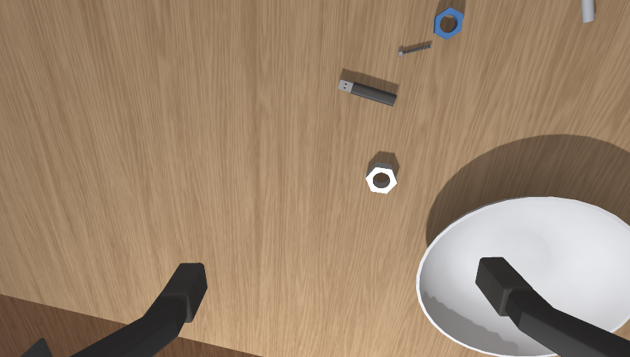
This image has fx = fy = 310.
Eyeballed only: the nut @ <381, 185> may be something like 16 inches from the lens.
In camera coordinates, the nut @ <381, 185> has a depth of 12.2 inches.
